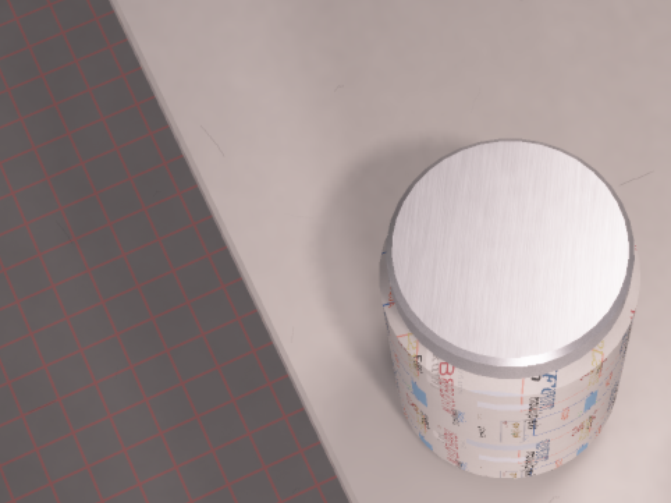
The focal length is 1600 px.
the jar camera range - 48.3 cm.
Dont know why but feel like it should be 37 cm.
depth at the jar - 48.3 cm.
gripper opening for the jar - 7.9 cm.
